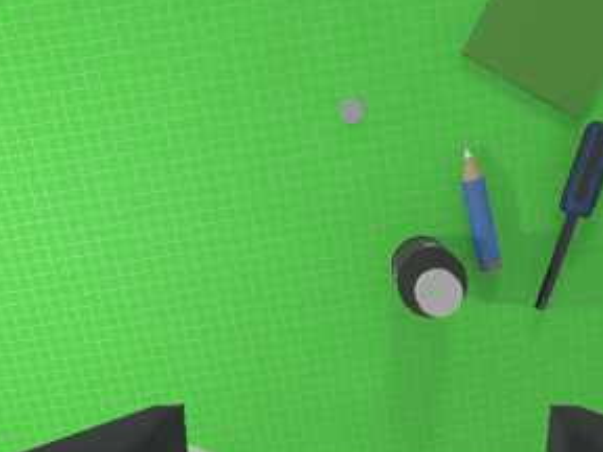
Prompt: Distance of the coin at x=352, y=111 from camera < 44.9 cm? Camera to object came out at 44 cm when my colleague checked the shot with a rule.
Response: Yes

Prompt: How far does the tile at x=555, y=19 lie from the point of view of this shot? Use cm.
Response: 41.5

